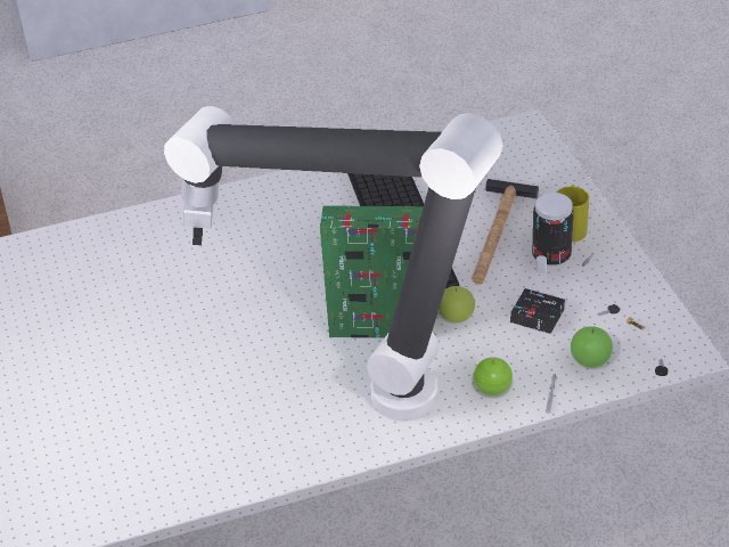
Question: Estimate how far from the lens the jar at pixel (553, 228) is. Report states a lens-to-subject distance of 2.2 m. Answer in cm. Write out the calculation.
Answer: Depth ≈ 220.0 cm (as stated)
There's nothing to calculate: the depth is 220.0 cm.
